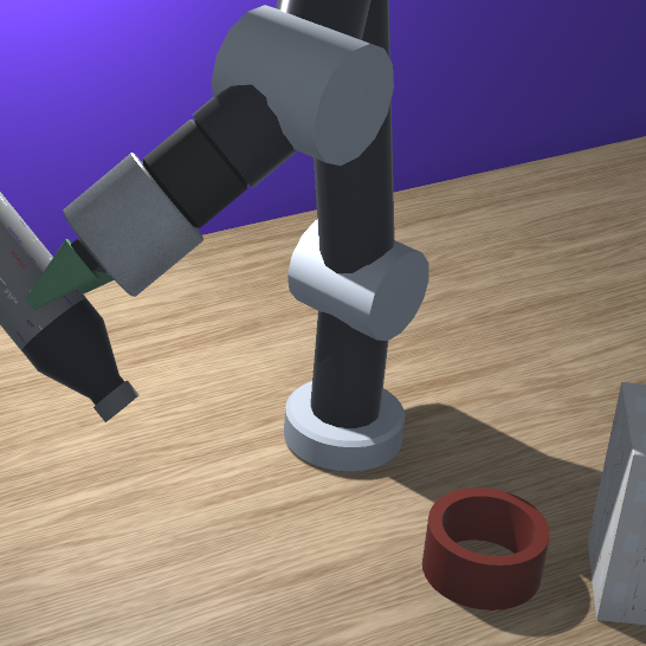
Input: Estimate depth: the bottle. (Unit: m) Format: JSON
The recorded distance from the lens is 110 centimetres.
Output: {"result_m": 1.1}
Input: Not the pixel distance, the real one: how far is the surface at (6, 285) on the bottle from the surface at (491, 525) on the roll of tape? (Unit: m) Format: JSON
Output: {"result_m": 0.52}
